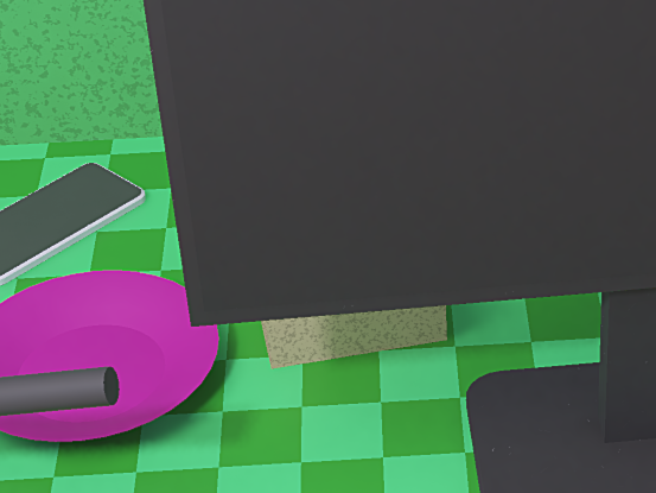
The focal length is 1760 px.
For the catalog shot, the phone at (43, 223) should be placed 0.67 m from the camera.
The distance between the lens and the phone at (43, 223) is 1.345 m.
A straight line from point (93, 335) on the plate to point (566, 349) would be 0.329 m long.
